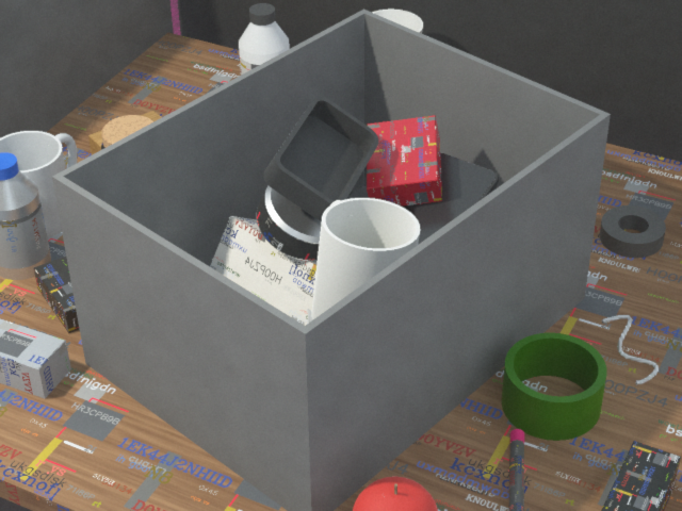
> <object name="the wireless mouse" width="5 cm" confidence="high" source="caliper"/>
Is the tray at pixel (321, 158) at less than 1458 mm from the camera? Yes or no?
yes
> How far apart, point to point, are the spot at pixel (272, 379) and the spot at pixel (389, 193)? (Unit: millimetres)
274 mm
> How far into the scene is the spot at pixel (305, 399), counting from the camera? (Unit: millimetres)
1009 mm
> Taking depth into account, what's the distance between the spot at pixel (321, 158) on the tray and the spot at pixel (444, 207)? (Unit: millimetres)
126 mm
